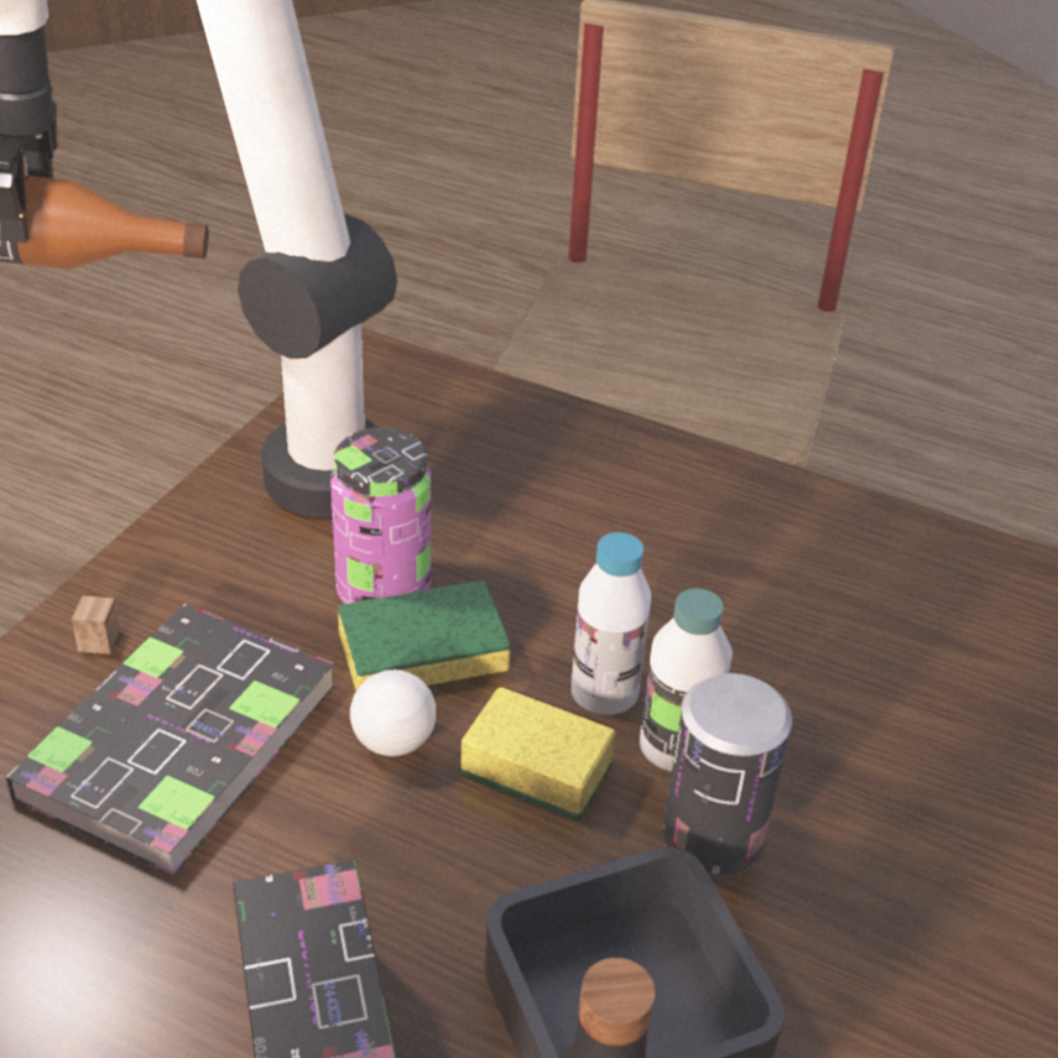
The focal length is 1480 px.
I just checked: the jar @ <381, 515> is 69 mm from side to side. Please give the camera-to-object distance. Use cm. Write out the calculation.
True size = 6.9 cm (given)
Edge pixels: (332, 516), (430, 511)
Size in pixels = sqrt((430 - 332)^2 + (516 - 511)^2) = 98 px
Depth = focal length * true size / size in pixels = 1480 * 6.9 / 98 = 104.2 cm
